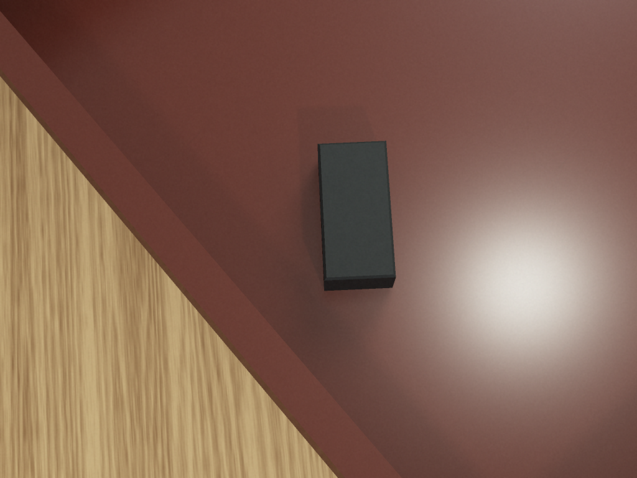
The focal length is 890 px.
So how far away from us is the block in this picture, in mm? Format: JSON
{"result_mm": 345}
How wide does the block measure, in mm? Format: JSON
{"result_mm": 27}
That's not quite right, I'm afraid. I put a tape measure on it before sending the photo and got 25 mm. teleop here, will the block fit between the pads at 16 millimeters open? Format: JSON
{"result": false}
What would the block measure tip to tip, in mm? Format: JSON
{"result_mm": 53}
